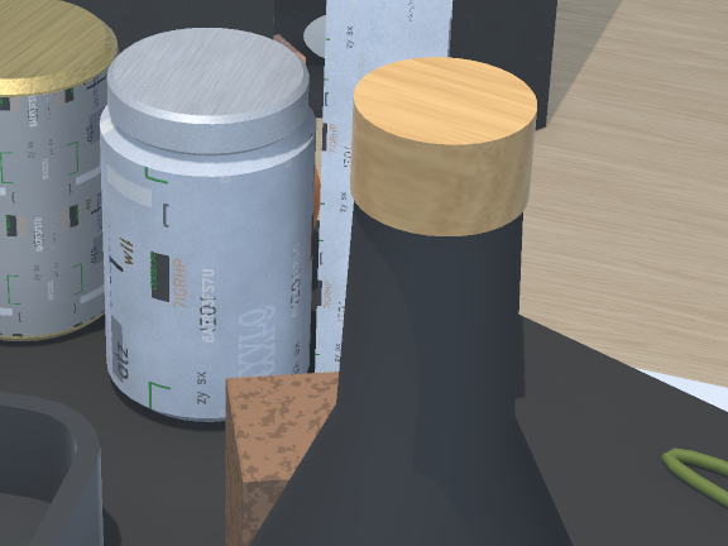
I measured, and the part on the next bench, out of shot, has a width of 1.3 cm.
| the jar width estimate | 7.2 cm |
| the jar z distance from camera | 72.9 cm |
